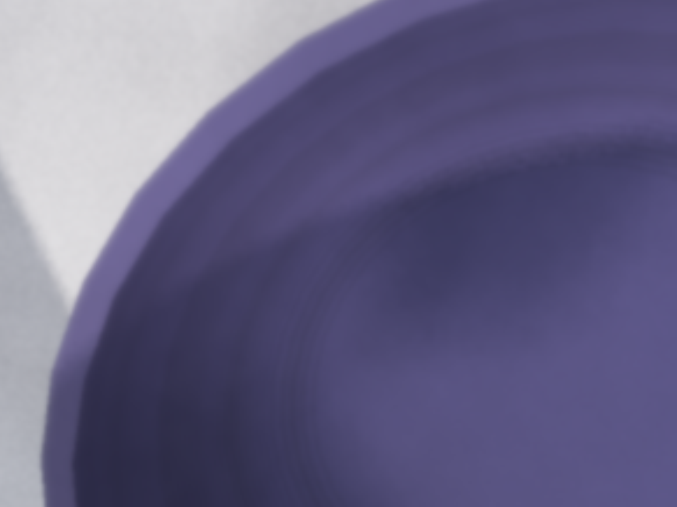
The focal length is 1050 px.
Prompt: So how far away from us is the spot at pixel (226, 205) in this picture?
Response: About 10 cm

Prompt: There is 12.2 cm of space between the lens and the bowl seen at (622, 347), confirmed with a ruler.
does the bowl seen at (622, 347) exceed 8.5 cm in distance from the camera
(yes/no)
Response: Yes

